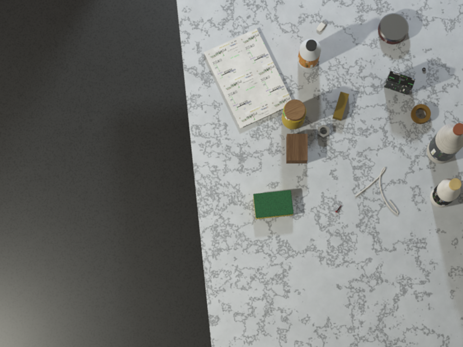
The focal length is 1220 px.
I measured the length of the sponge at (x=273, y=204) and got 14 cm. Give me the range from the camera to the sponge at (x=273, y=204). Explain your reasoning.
Actual size = 14.0 cm (given)
Endpoints: (254, 206), (292, 202)
Apparent size = √((292 − 254)² + (206 − 202)²) = 38 px
Distance = focal length × actual size ÷ apparent size = 1220 × 14.0 ÷ 38 = 449.5 cm
